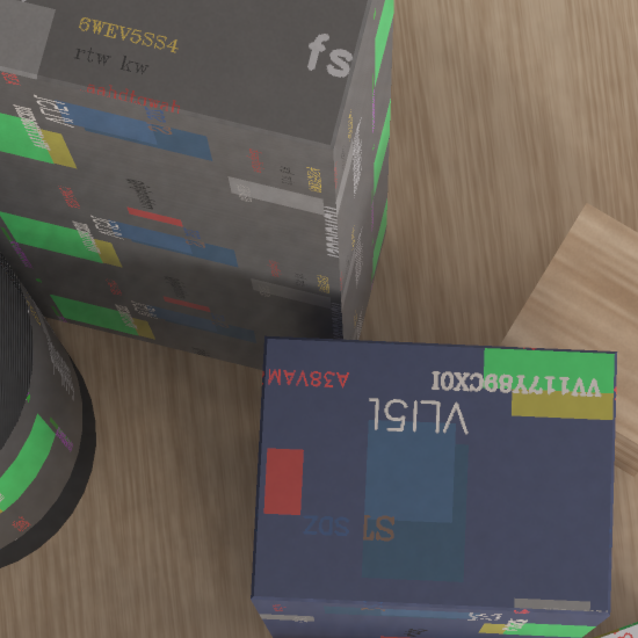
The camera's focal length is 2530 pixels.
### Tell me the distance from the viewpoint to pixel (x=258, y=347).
approx. 30.4 inches

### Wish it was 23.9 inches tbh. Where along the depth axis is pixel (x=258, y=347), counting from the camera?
approx. 30.4 inches

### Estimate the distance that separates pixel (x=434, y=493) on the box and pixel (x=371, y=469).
approx. 0.7 inches

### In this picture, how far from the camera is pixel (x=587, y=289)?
approx. 29.9 inches

